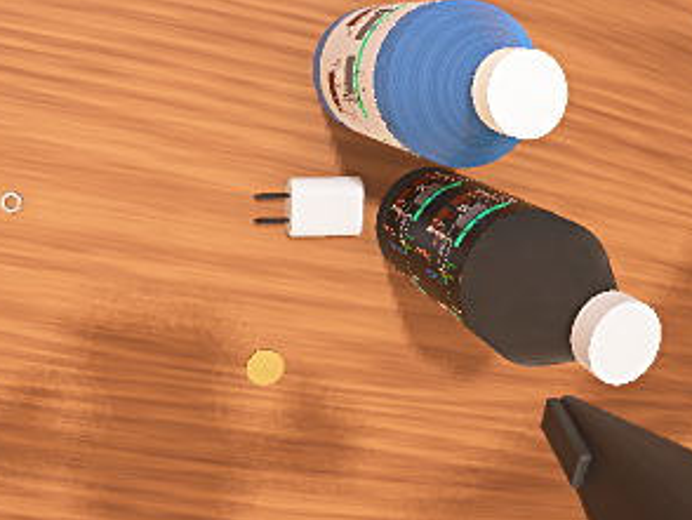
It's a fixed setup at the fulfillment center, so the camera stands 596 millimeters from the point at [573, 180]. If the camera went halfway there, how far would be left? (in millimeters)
298
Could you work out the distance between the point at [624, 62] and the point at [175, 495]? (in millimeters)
435
